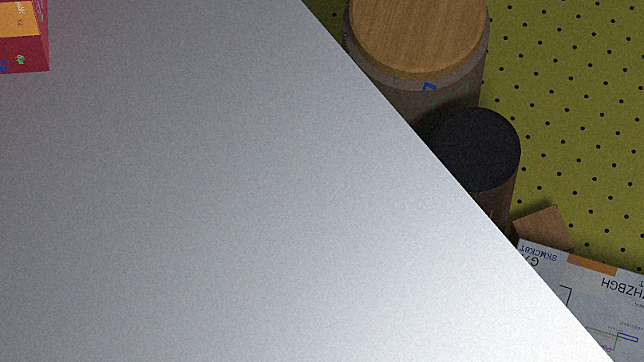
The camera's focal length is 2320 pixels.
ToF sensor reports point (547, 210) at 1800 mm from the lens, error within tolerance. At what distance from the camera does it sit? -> 1800 mm
